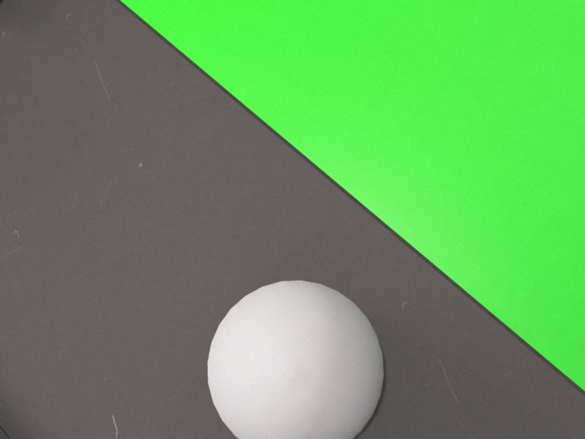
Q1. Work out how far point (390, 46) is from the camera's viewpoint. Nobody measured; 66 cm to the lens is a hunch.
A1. The camera depth at point (390, 46) is 133.3 cm.

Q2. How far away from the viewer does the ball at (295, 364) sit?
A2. The range from the camera to the ball at (295, 364) is 26 cm.

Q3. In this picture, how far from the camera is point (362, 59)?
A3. The camera depth at point (362, 59) is 133.3 cm.

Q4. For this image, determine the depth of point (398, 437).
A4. In camera coordinates, point (398, 437) has a depth of 32 cm.

